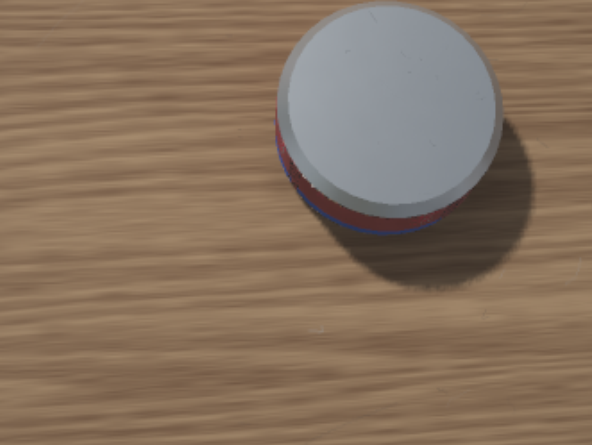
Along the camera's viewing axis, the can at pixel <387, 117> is 14.8 in out.
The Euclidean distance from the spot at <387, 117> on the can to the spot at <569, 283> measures 4 in.
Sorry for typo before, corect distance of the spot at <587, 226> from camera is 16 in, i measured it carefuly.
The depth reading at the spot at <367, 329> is 15.4 in.
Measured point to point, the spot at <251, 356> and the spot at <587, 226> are 5.7 in apart.
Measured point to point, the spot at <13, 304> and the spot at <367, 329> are 5.2 in apart.
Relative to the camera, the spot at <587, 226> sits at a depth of 16 in.
